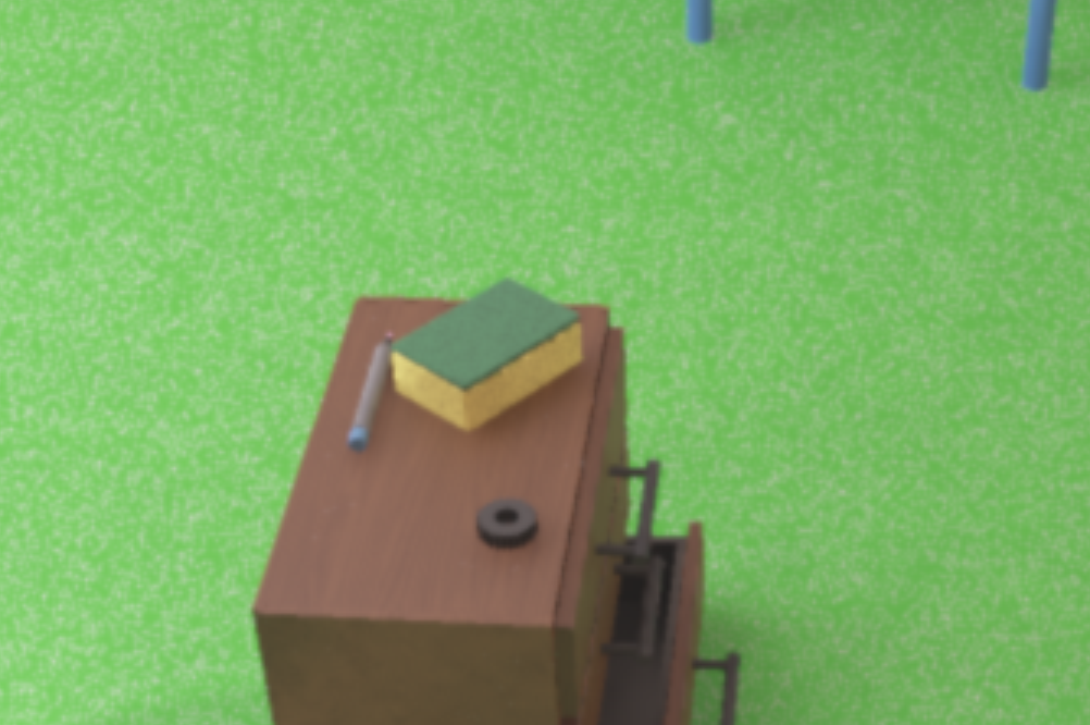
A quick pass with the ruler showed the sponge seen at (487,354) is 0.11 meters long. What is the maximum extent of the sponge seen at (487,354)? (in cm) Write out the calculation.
Real size ≈ 11.0 cm, as given
No estimate is needed, so the answer is 11.0 cm.
